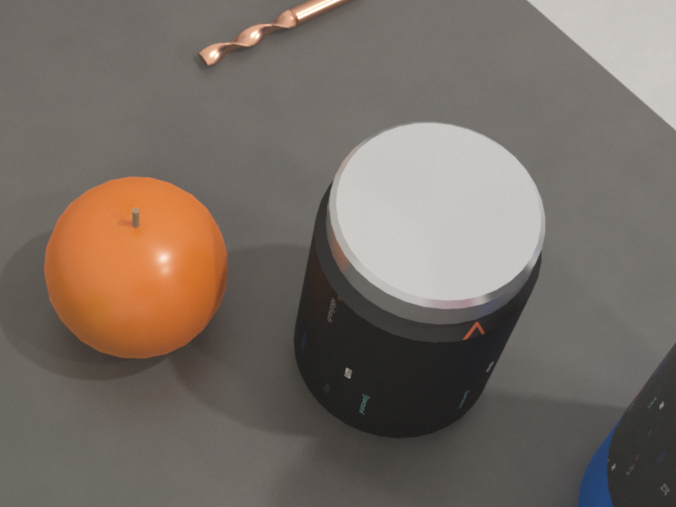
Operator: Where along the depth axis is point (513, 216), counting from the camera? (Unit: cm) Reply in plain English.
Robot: Point (513, 216) is at a depth of 46.8 centimeters.
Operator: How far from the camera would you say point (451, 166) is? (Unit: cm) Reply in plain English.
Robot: The depth of point (451, 166) is 47.6 centimeters.
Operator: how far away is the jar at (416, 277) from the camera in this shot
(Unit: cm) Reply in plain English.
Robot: The jar at (416, 277) has a depth from the camera of 45.3 centimeters.
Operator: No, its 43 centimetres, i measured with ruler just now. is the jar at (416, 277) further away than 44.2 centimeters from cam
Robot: no
